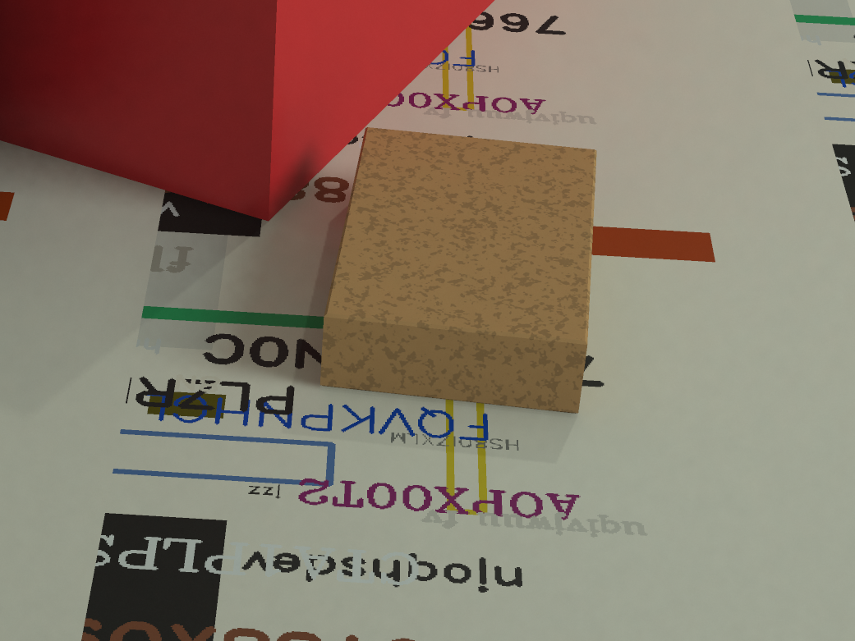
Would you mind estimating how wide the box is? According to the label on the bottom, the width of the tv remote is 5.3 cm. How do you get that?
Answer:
Distance ≈ 68.0 cm
Opposite edges: (338, 254), (590, 282)
Span in pixels = √((590 − 338)² + (282 − 254)²) = 254 px
Focal length ≈ 2310 px
Actual span = distance × span in pixels / focal length = 68.0 × 254 / 2310 = 7.5 cm
